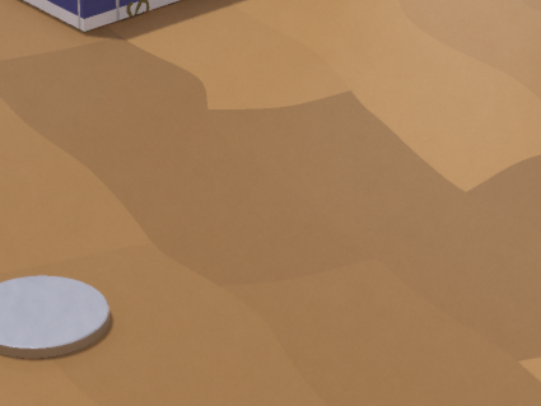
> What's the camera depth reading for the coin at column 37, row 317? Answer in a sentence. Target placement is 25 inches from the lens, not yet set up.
The camera depth at the coin at column 37, row 317 is 13.6 inches.
